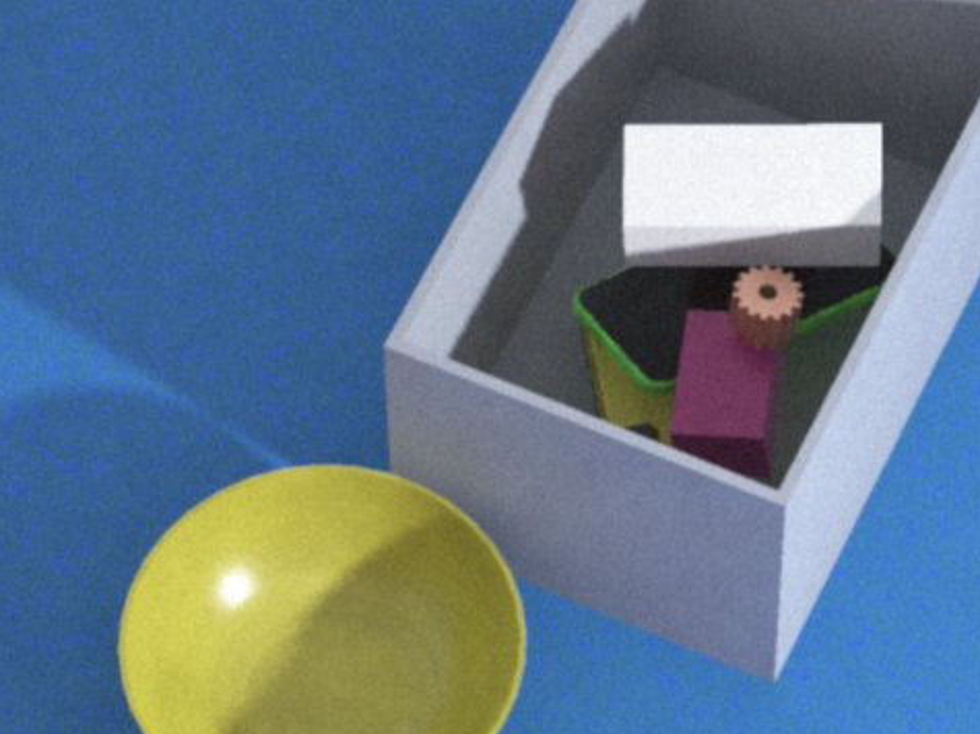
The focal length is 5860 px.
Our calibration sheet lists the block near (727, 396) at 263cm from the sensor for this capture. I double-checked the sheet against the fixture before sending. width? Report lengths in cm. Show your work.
Distance from the camera = 263.0 cm (given)
Endpoints: (678, 385), (780, 400)
Apparent span = sqrt((780 - 678)**2 + (400 - 385)**2) = 103 px
Physical span = distance from the camera * apparent span / focal length = 263.0 * 103 / 5860 = 4.6 cm
